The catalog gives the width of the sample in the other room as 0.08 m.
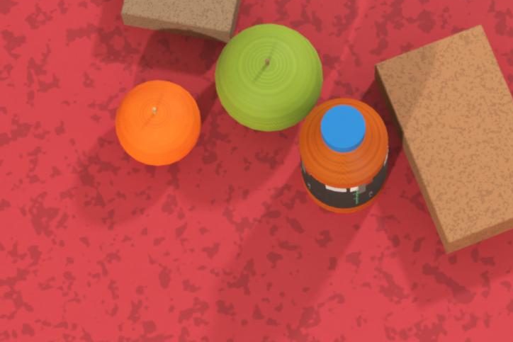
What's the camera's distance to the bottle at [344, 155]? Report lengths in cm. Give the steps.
Actual size ~ 5.9 cm
Opposite edges: (300, 155), (387, 155)
Size in the image = 387 - 300 = 87 px
Focal length ~ 2750 px
Depth = focal length * actual size / size in the image = 2750 * 5.9 / 87 = 186.5 cm
